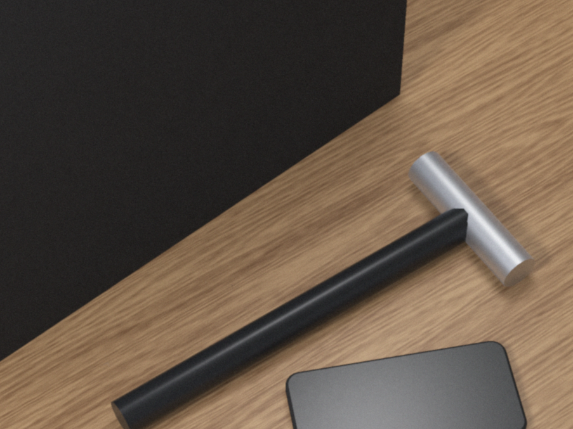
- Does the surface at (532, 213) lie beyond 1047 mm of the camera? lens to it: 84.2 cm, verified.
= no
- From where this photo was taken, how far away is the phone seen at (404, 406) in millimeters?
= 771
